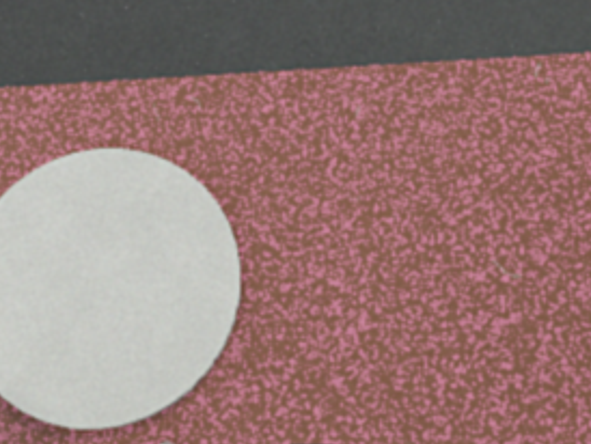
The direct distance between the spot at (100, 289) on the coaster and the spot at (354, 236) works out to 3.4 inches.
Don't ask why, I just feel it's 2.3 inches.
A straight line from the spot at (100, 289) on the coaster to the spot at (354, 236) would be 3.4 inches long.
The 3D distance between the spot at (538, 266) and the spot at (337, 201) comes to 2.6 inches.
